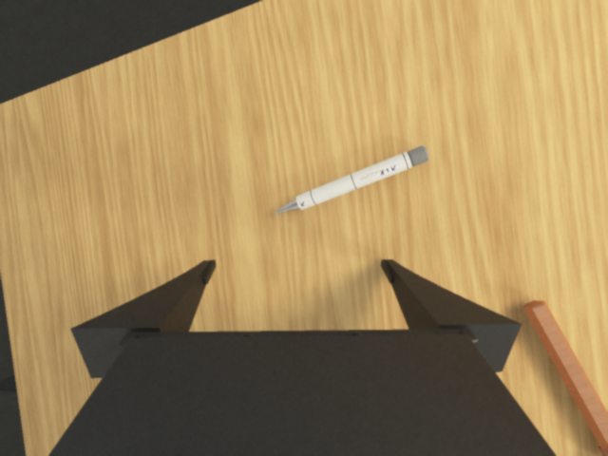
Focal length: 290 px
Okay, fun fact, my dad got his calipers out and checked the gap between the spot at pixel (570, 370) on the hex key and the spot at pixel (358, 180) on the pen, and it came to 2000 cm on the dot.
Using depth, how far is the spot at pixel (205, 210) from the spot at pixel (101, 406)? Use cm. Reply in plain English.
Roughly 13.8 cm in a straight line.
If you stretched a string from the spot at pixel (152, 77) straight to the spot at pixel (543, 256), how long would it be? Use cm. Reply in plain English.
It's about 25.8 cm.
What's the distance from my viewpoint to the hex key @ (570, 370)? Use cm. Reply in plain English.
The hex key @ (570, 370) sits about 12.8 cm away.
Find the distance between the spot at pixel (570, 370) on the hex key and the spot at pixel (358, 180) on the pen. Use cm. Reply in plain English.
I think there's been a mix-up: it looks like 12.9 cm, not 2000 cm.
